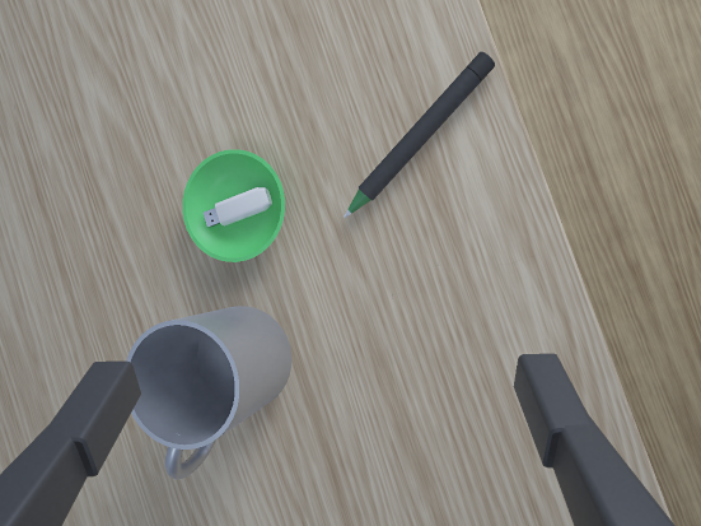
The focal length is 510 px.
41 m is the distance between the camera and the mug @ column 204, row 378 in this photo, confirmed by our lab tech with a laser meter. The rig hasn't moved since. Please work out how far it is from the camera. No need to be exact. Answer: About 41cm, going by the photo. Is 41 m a typo?
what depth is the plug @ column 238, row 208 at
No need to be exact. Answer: 38cm
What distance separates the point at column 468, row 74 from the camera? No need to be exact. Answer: 34cm
